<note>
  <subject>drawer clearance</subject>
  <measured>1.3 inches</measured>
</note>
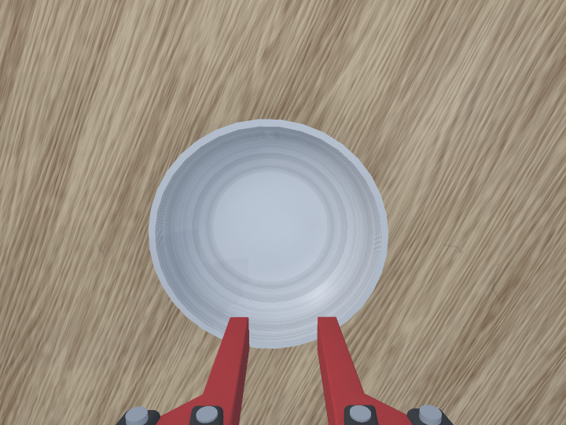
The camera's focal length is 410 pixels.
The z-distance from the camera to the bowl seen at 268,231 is 8.2 inches.
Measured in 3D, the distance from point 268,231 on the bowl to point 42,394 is 6.4 inches.
